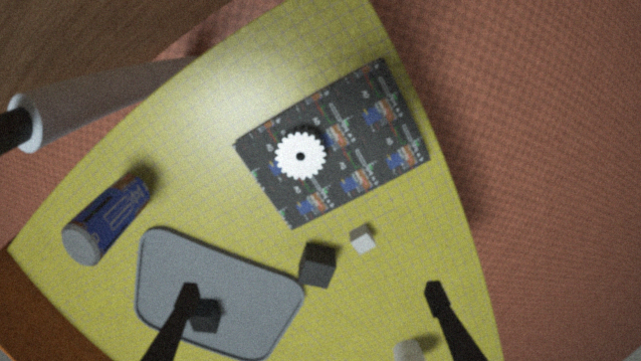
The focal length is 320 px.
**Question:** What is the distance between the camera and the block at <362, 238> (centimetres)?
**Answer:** roughly 37.9cm

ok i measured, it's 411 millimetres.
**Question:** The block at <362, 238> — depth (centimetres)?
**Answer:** 41.1cm

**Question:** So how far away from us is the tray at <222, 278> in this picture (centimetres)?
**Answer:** roughly 46.5cm

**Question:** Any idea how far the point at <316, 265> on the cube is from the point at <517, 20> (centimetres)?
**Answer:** roughly 124.2cm

